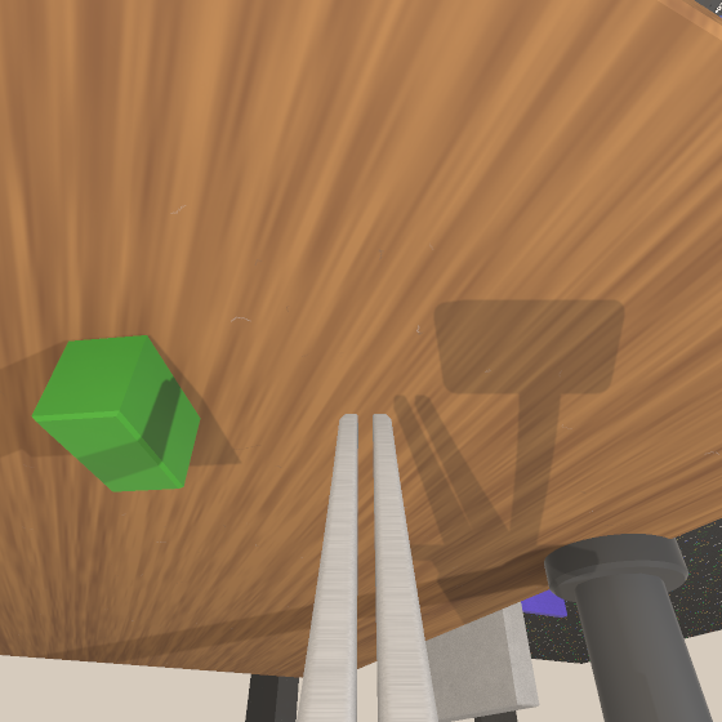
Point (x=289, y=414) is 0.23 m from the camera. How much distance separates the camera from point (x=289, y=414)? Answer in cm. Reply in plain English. Point (x=289, y=414) is at a depth of 23cm.
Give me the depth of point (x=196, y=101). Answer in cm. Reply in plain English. Point (x=196, y=101) has a depth from the camera of 12.5cm.
